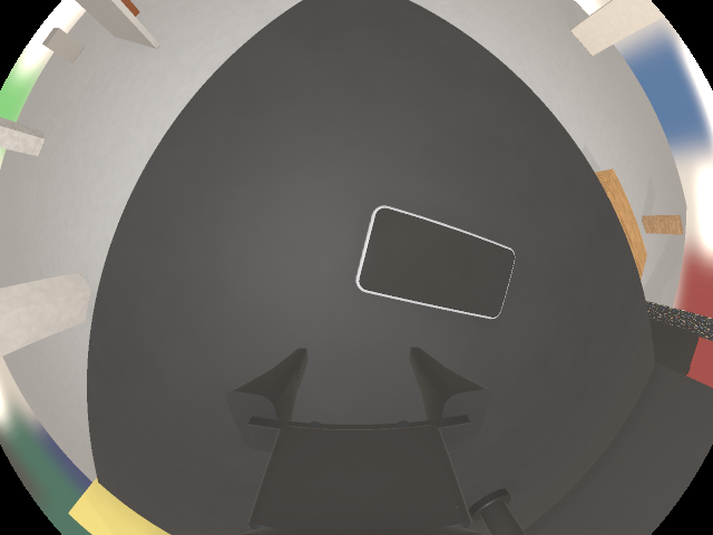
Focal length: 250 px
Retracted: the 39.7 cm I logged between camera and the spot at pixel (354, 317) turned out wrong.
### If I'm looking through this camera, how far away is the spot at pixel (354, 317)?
roughly 20.4 cm

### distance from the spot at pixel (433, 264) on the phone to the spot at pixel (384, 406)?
roughly 14.5 cm

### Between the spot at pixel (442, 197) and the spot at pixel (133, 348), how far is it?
roughly 35.8 cm

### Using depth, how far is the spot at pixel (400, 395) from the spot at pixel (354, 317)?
roughly 9.5 cm

